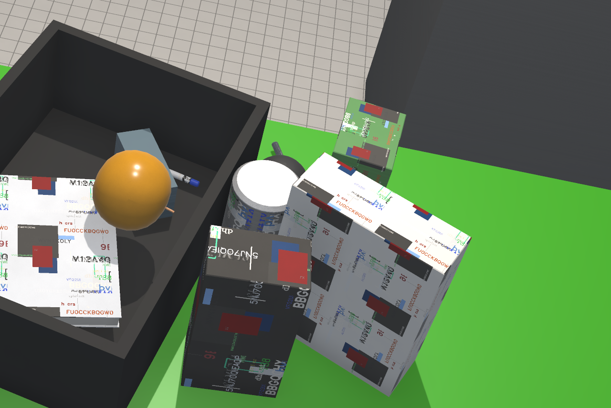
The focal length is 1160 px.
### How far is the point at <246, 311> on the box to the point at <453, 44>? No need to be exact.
109 centimetres.

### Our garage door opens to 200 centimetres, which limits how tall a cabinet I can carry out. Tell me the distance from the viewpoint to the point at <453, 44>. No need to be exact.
202 centimetres.

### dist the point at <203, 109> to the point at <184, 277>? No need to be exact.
22 centimetres.

